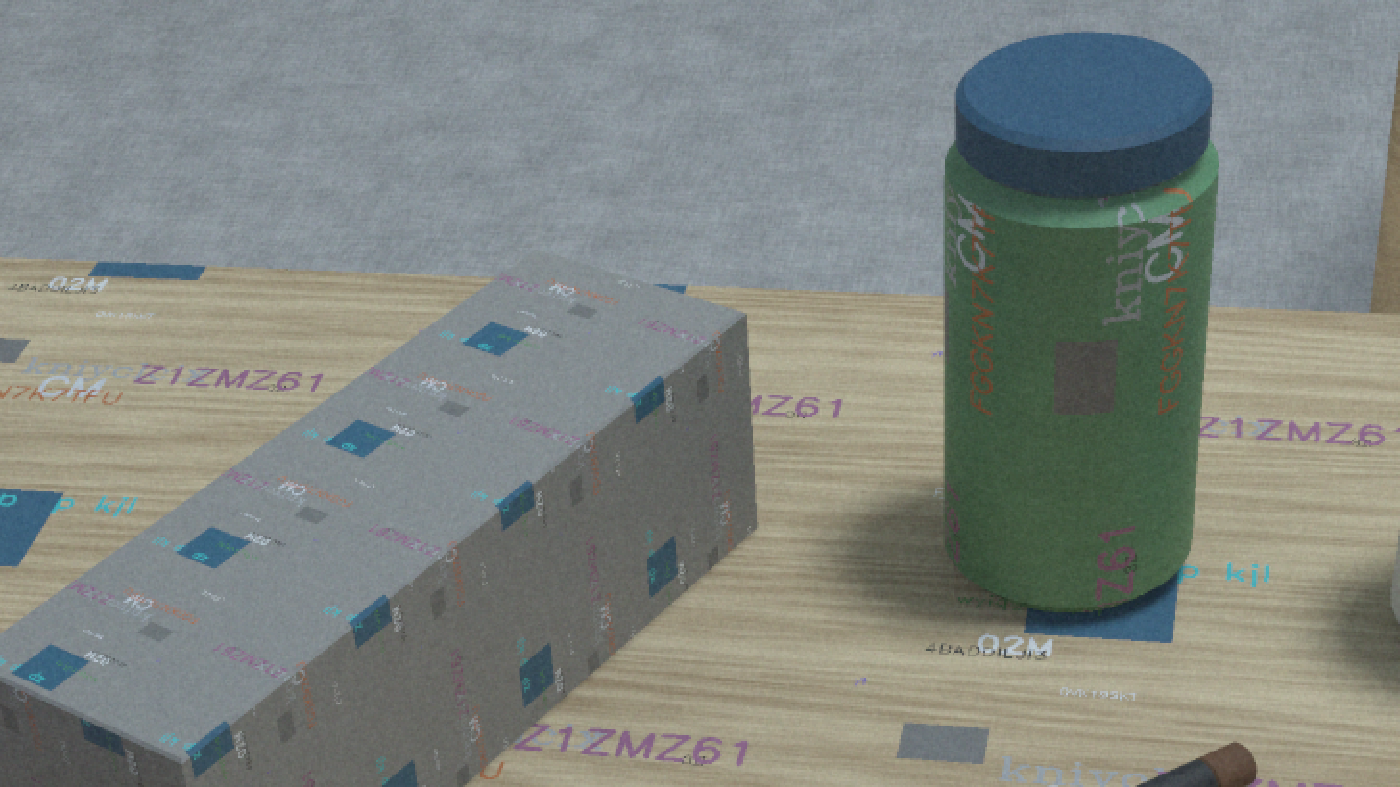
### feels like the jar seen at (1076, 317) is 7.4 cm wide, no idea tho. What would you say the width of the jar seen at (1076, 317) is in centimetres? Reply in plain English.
Measured across, the jar seen at (1076, 317) comes to 6.2 cm.

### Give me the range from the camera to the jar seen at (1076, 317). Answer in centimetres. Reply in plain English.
The range from the camera to the jar seen at (1076, 317) is 65.8 cm.

